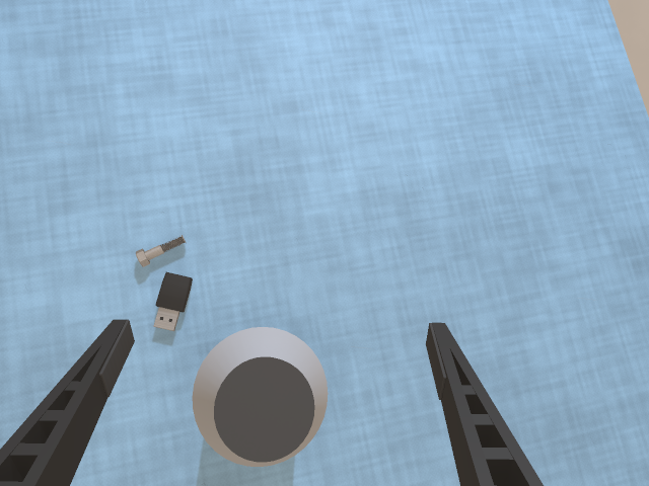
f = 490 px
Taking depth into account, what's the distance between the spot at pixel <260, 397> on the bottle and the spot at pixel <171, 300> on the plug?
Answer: 16.2cm.
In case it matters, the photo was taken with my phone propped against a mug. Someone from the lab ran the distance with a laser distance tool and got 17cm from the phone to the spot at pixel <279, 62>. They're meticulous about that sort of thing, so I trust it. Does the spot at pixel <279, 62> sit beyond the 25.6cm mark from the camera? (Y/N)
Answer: N.
